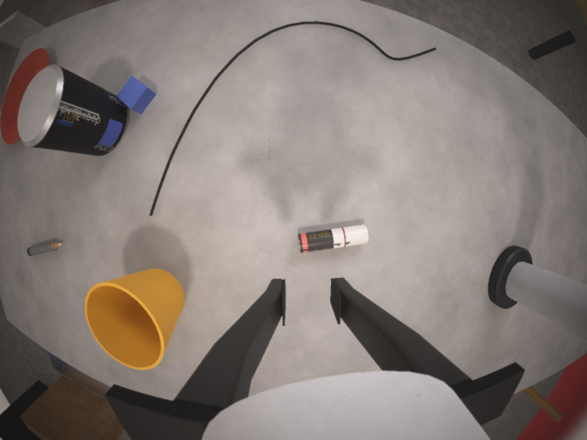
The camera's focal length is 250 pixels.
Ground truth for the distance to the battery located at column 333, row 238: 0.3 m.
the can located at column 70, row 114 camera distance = 0.177 m.
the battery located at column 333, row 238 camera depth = 0.3 m.
